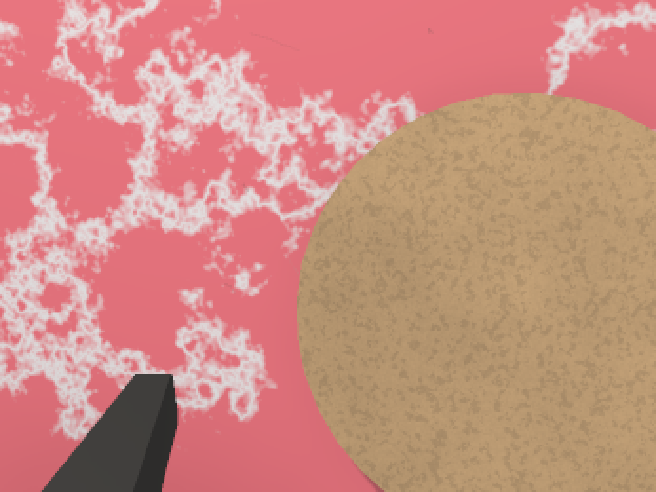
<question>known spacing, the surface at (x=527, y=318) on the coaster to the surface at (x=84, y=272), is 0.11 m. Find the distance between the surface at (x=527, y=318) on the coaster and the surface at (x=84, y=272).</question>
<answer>0.11 m</answer>
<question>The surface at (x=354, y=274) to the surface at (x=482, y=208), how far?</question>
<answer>0.033 m</answer>
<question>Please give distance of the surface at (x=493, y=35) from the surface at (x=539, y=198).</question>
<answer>0.037 m</answer>
